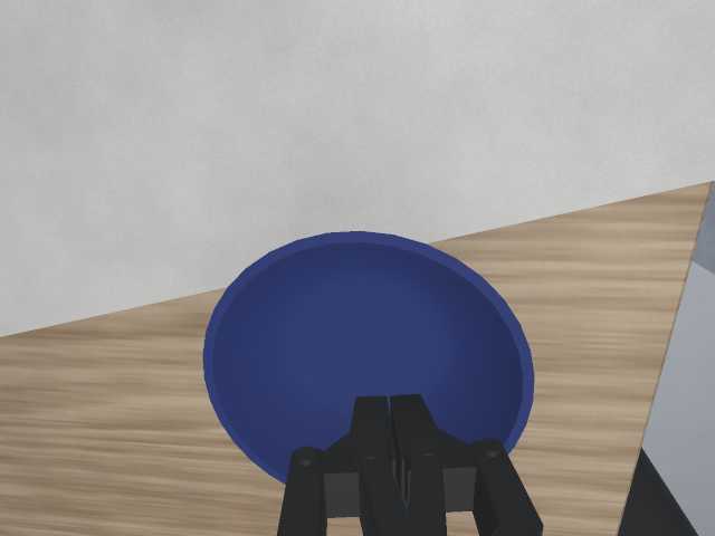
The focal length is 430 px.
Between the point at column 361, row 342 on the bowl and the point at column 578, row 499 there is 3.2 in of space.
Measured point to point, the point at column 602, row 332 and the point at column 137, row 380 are 5.1 in apart.
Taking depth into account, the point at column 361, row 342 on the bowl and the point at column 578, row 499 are 3.2 in apart.
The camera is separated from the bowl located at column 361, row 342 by 4.3 in.
